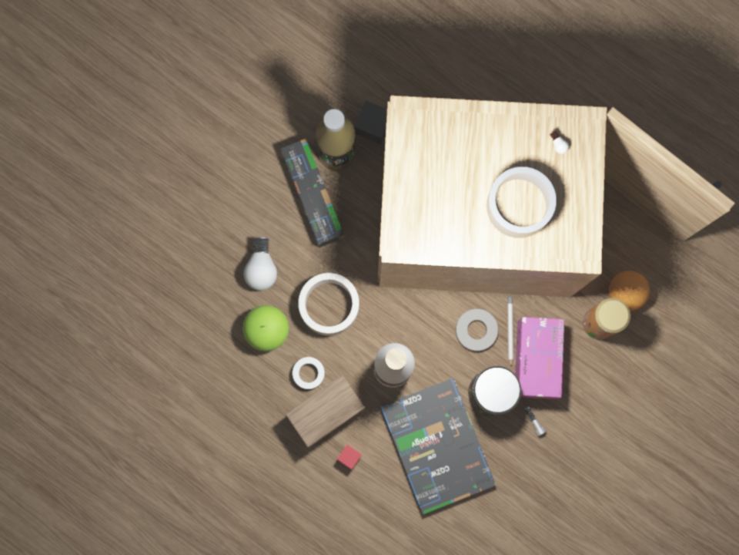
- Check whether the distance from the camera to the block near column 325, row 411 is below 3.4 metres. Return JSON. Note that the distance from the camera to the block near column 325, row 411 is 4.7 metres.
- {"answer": false}
